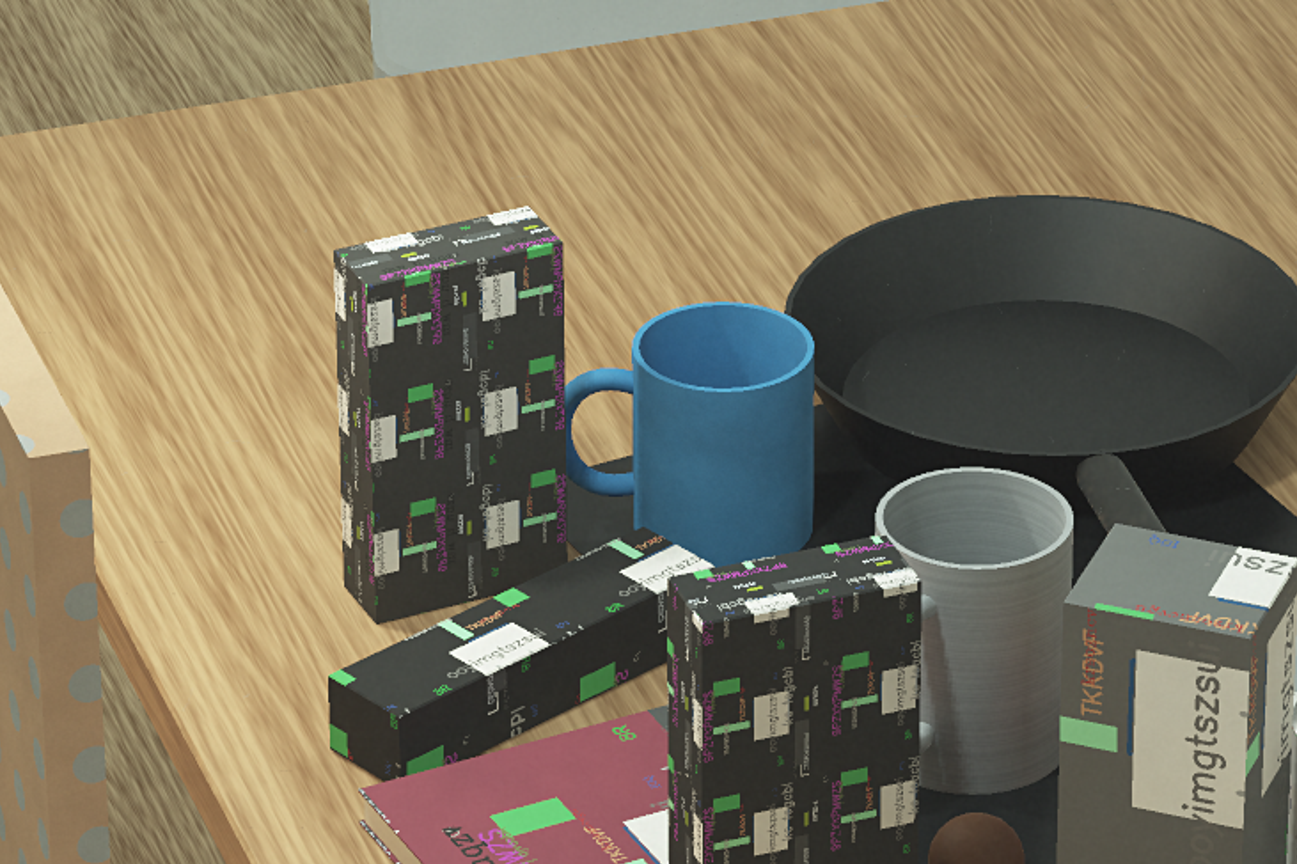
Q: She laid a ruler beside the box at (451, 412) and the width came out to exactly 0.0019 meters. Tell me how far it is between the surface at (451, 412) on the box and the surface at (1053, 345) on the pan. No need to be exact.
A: 0.4 meters
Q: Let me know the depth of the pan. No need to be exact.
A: 3.6 meters from the camera.
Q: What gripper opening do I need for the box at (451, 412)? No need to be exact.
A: Roughly 0.1 meters. The 0.0019 meters figure must have the wrong number or unit.
